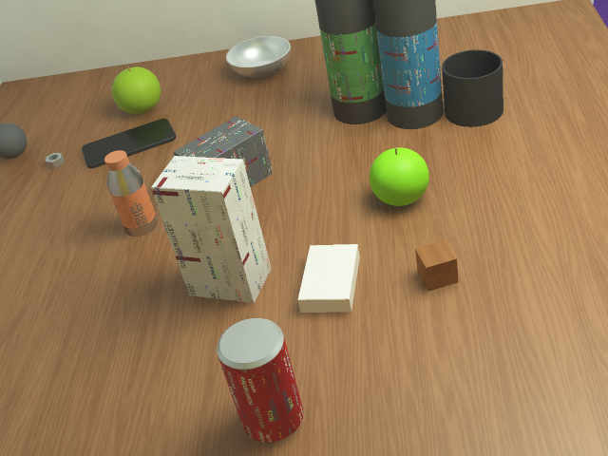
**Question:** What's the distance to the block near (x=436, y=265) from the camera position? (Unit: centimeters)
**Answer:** 93.2

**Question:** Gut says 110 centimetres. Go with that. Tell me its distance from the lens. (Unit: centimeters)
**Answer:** 93.2

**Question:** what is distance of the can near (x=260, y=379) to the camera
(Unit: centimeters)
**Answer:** 75.8

